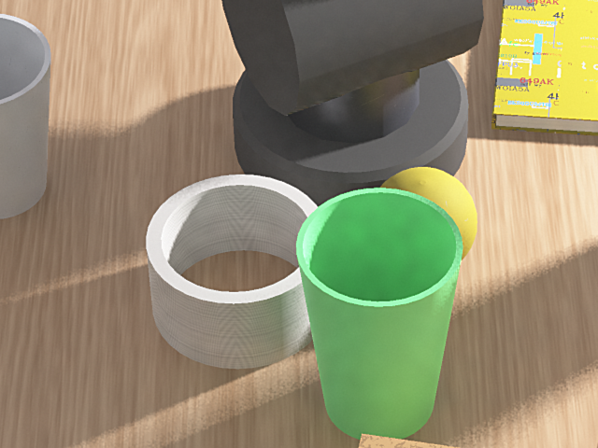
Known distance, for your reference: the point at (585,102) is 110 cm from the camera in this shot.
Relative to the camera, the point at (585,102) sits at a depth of 110 cm.
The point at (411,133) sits 105.8 cm from the camera.
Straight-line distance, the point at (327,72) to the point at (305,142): 6.4 cm.
